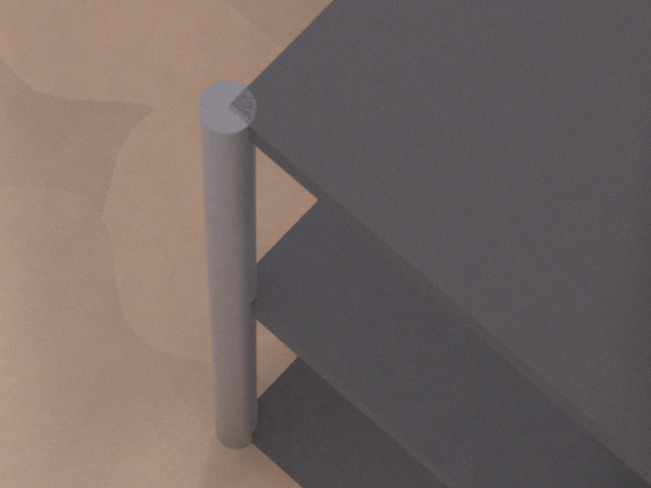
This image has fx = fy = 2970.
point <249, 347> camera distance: 111.3 centimetres
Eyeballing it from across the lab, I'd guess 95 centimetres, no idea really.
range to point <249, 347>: 111.3 centimetres
